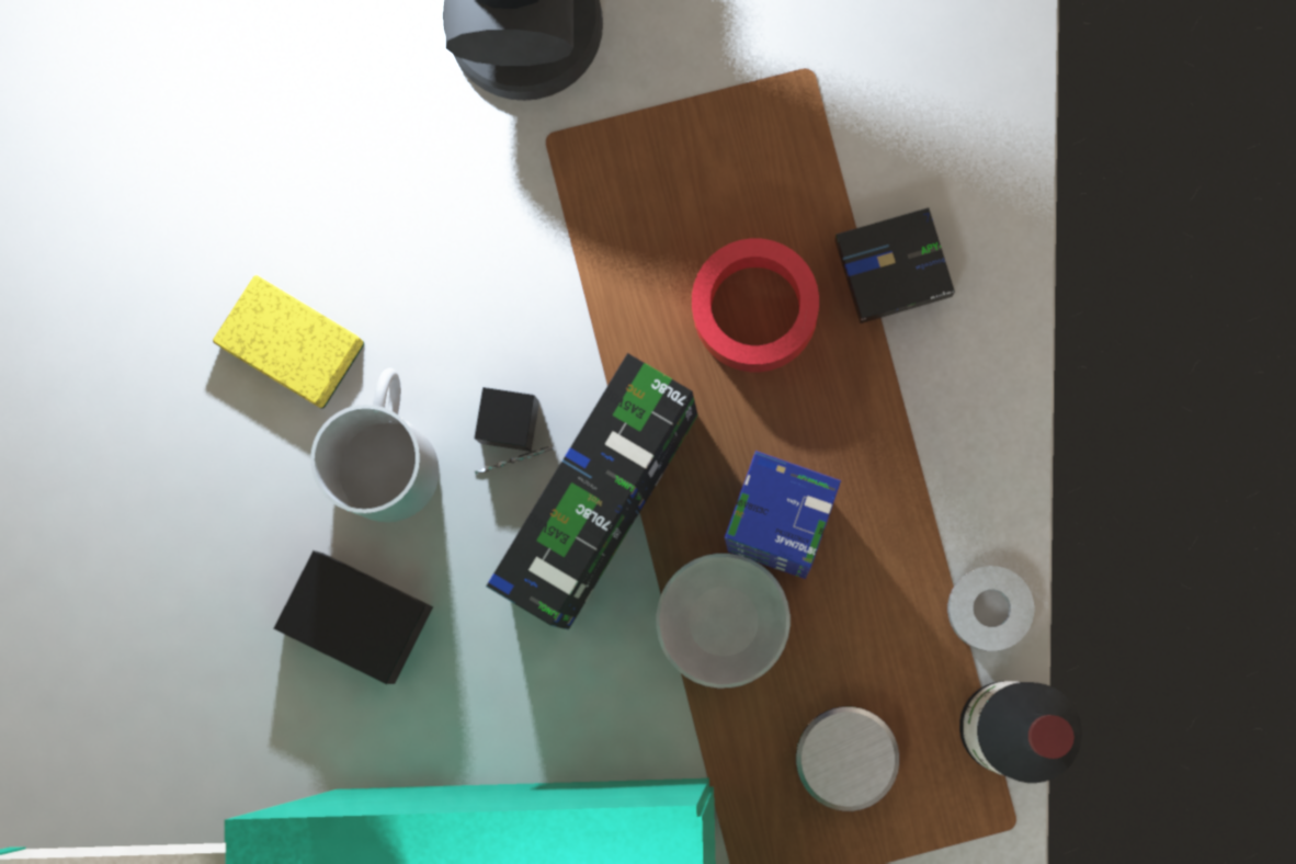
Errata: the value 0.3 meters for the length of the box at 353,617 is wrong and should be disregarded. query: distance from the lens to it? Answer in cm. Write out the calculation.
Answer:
True size ≈ 11.0 cm
Edge pixels: (293, 588), (413, 647)
Size in pixels = sqrt((413 - 293)^2 + (647 - 588)^2) = 134 px
Focal length ≈ 2160 px
Depth = focal length * true size / size in pixels = 2160 * 11.0 / 134 = 177.3 cm
